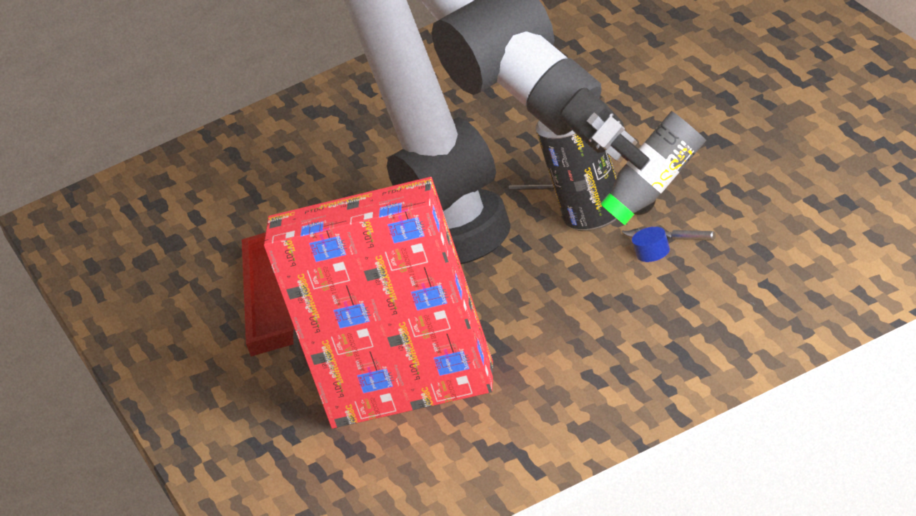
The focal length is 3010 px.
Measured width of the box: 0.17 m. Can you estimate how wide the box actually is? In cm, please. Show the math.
Actual size = 17.0 cm (your figure)
There's nothing to calculate: the width is 17.0 cm.
